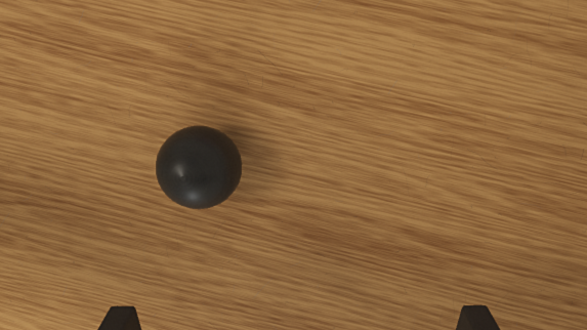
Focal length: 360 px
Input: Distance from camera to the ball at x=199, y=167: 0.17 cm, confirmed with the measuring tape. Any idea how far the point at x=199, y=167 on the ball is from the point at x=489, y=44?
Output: ~14.2 cm
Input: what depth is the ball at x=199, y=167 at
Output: About 15.6 cm, going by the photo. Is 0.17 cm a typo?
